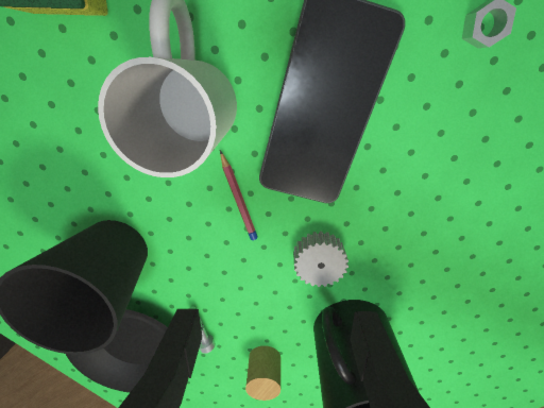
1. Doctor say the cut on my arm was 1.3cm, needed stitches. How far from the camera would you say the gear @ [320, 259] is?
27.8cm
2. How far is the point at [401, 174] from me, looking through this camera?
26.2cm
